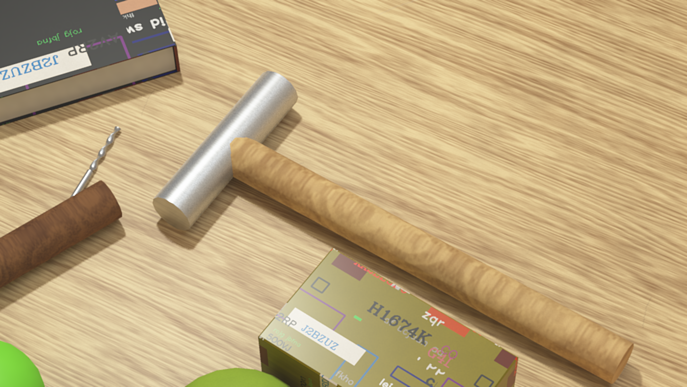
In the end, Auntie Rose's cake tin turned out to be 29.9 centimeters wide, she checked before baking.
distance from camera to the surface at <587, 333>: 93 centimeters
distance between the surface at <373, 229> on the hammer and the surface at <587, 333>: 13.4 centimeters
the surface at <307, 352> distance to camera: 86.9 centimeters
